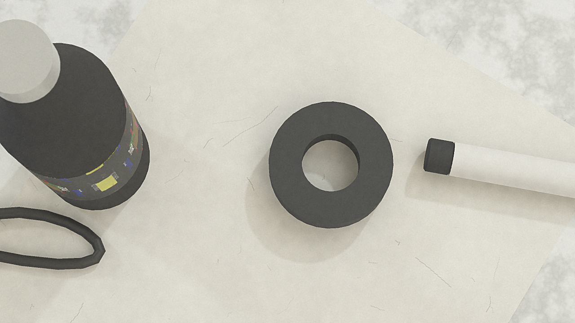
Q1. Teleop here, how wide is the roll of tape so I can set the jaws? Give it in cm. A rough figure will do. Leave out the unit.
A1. 7

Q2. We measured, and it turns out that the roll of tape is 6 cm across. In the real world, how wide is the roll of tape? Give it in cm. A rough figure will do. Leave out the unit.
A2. 6

